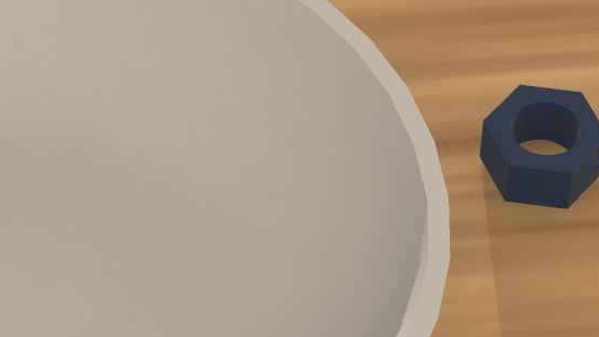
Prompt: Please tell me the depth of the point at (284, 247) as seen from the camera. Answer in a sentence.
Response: The point at (284, 247) is at a depth of 473 millimetres.

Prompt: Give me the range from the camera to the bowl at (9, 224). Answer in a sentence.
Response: The depth of the bowl at (9, 224) is 478 millimetres.

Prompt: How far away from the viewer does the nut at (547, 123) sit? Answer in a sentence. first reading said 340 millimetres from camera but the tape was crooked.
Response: The distance from the camera to the nut at (547, 123) is 493 millimetres.

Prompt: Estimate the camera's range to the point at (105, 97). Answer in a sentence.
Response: The point at (105, 97) has a depth from the camera of 490 millimetres.

